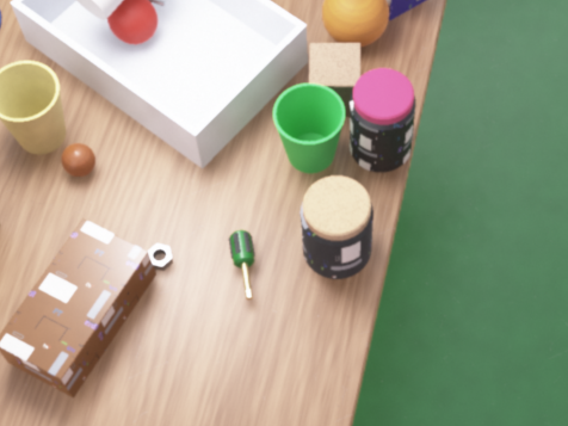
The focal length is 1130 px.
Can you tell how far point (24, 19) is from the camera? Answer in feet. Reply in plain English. Estimated at 4.7 feet.
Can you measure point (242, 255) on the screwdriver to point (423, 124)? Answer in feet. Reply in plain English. I get 3.8 feet.
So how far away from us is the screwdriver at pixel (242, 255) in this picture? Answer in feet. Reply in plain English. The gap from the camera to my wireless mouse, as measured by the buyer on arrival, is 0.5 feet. It's 4.2 feet away.
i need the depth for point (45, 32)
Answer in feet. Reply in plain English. It's roughly 4.6 feet from the lens.
